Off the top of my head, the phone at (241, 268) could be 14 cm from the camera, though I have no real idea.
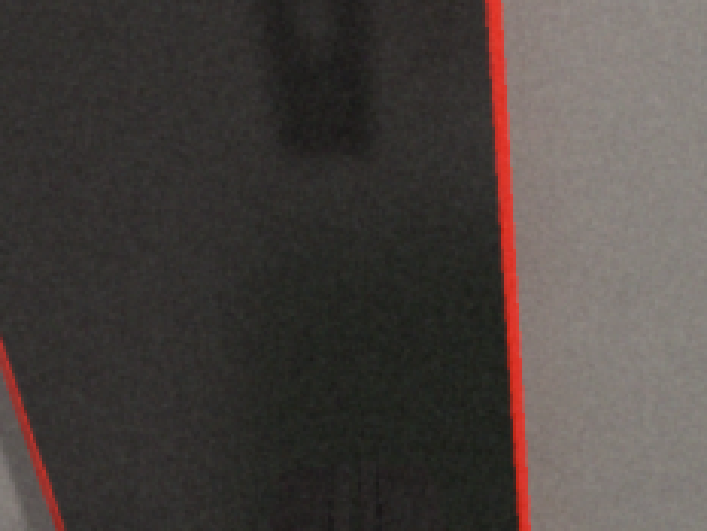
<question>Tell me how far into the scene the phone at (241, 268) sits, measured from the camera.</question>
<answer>approximately 16.5 cm</answer>
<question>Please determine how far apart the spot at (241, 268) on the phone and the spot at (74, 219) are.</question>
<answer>approximately 2.2 cm</answer>
